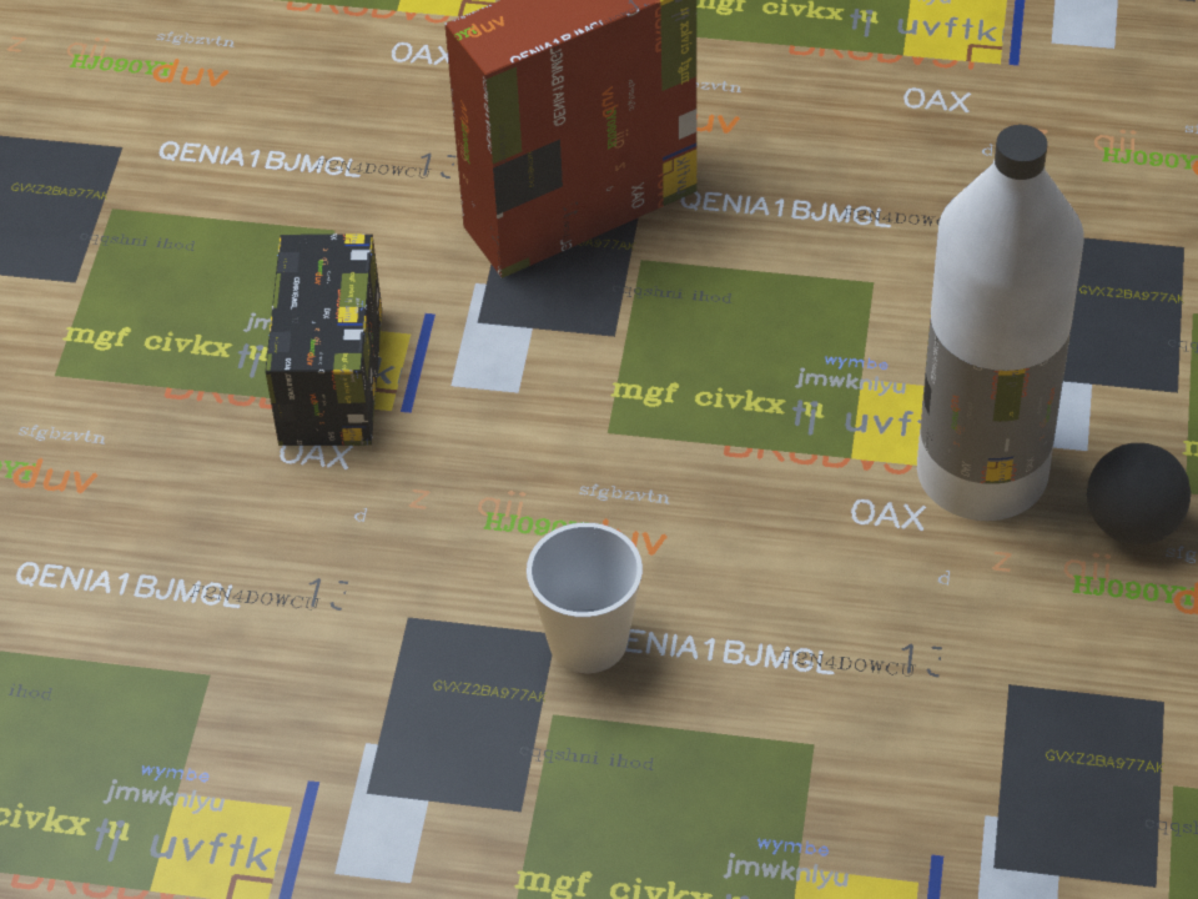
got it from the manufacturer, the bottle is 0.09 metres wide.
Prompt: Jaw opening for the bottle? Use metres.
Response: 0.09

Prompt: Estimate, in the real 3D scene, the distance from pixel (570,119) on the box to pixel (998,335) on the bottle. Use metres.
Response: 0.39

